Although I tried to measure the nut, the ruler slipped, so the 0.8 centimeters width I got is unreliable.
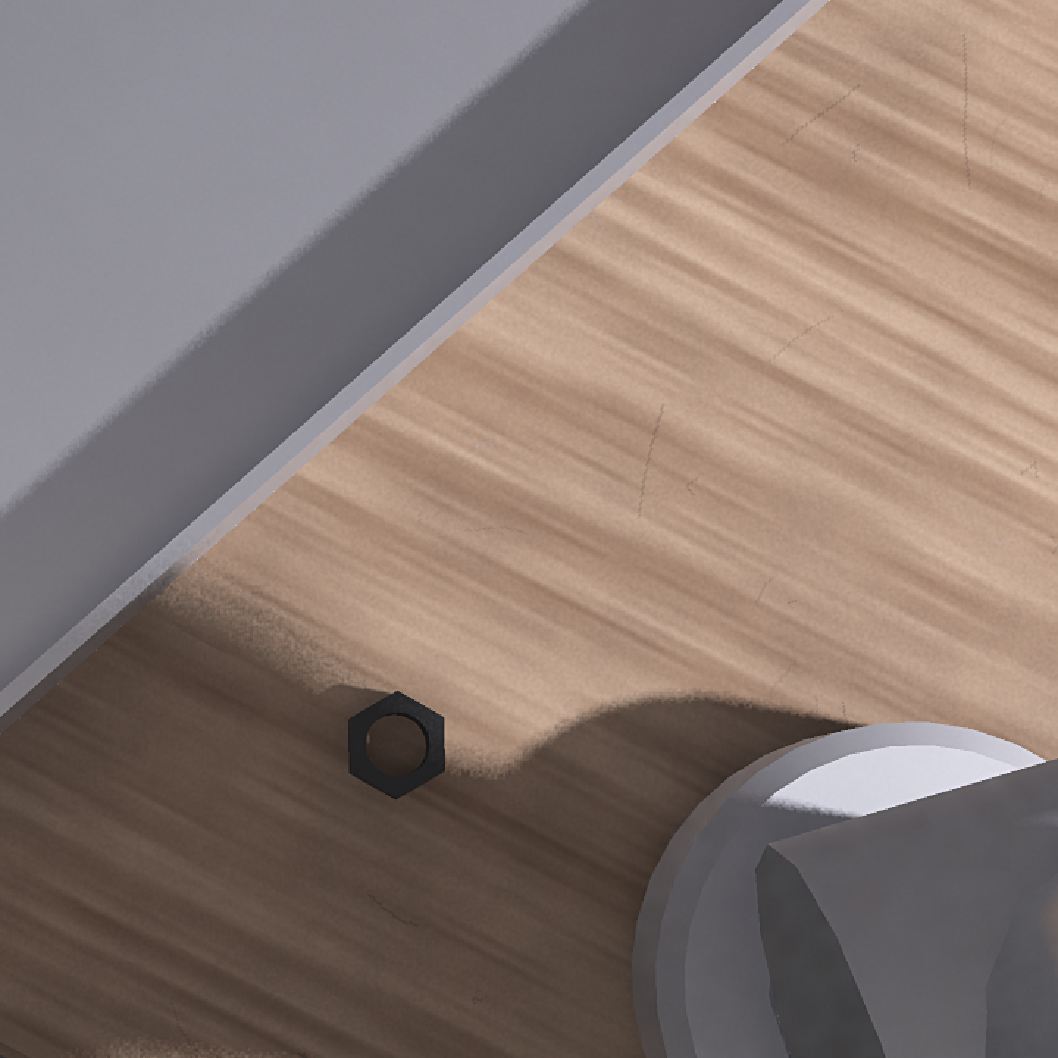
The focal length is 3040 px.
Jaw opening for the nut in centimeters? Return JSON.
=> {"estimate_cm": 1.6}
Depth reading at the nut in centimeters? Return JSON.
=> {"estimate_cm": 52}
